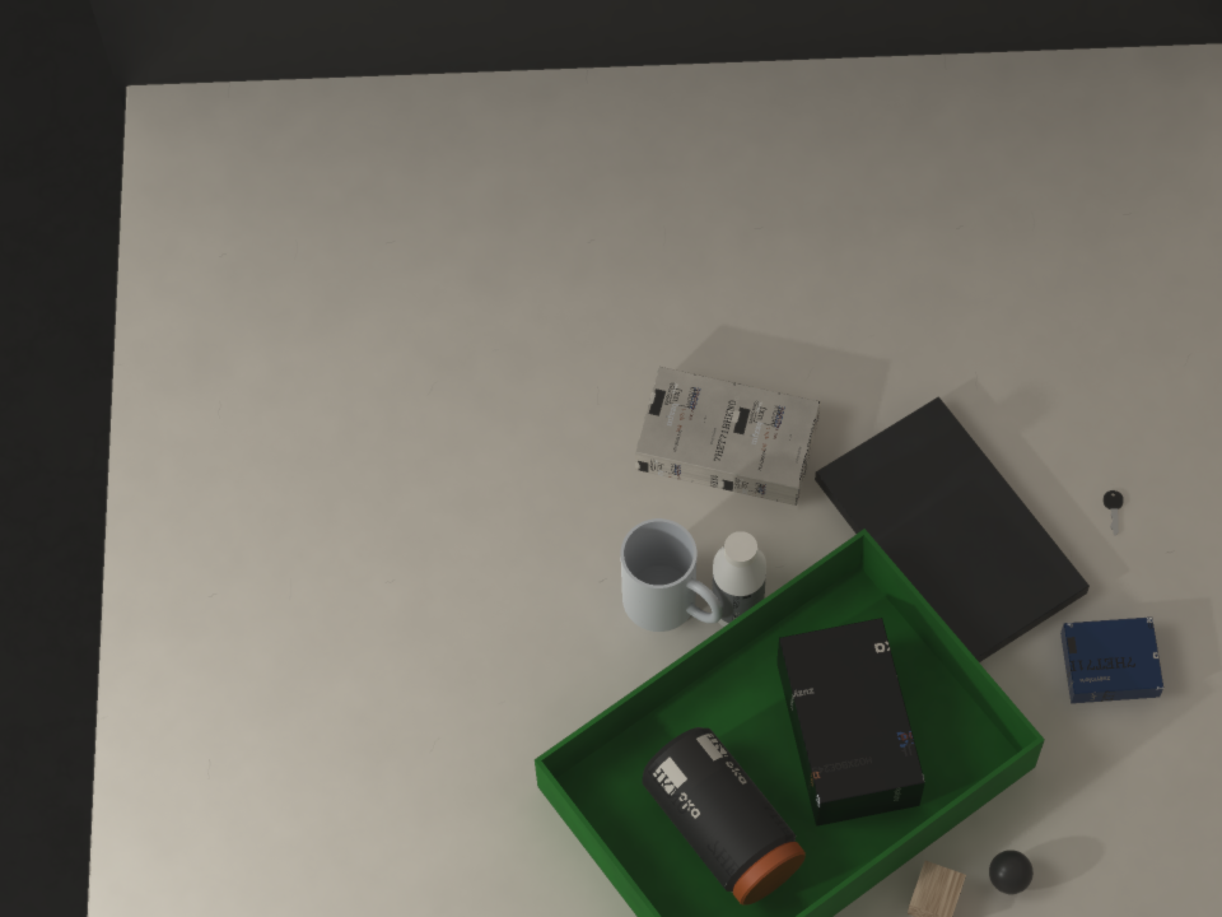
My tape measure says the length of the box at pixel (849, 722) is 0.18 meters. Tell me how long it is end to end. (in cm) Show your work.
Real span = 18.0 cm (your figure)
So the length is 18.0 cm.
